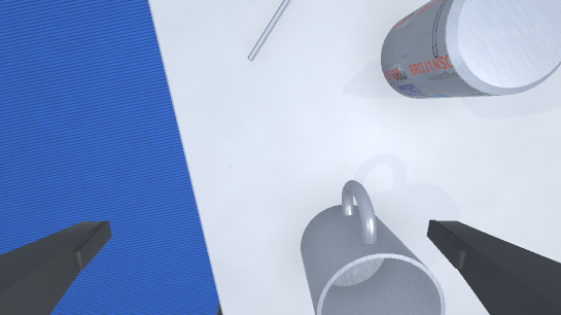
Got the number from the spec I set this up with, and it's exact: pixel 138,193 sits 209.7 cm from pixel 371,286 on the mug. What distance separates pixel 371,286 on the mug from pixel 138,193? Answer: 209.7 cm
